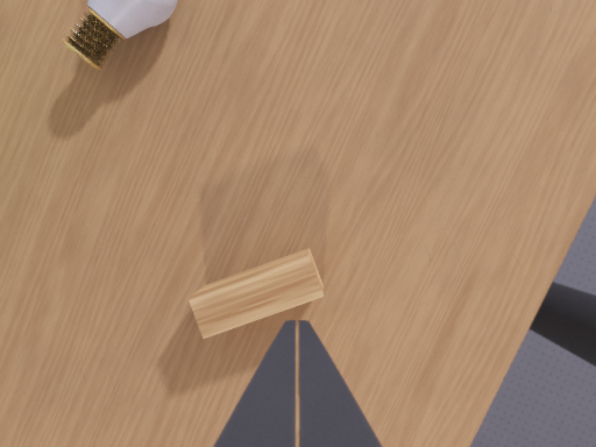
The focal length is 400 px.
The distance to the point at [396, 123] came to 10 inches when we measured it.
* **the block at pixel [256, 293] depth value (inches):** 9
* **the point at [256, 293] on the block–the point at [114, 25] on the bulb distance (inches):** 7
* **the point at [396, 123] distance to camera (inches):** 10
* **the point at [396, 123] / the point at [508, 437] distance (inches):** 45
